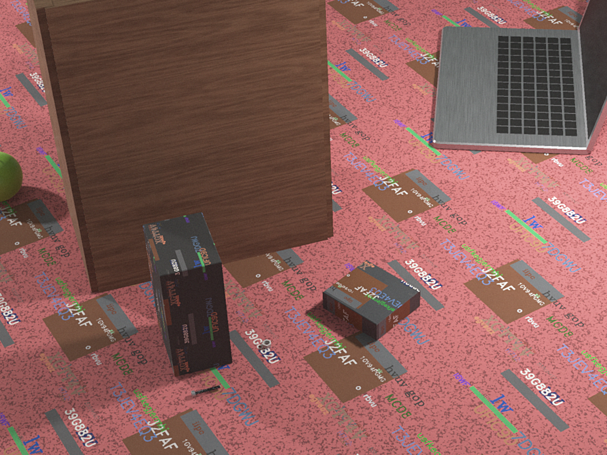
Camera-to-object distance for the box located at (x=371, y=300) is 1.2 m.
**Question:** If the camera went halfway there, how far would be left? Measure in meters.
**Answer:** 0.6 m

